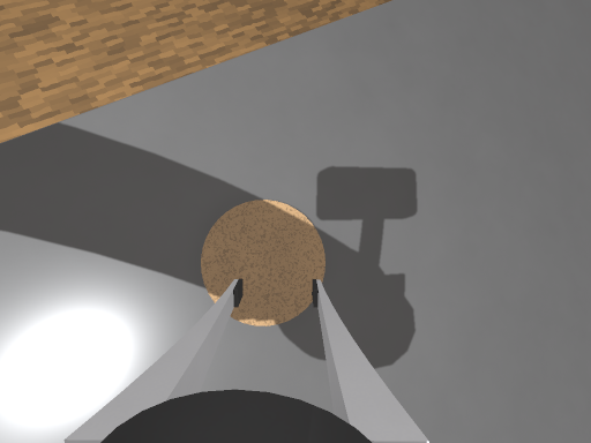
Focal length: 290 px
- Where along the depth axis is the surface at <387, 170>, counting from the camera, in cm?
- 25.3 cm
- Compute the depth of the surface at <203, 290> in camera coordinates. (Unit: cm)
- 19.5 cm
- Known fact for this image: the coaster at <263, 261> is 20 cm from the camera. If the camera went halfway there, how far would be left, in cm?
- 10 cm
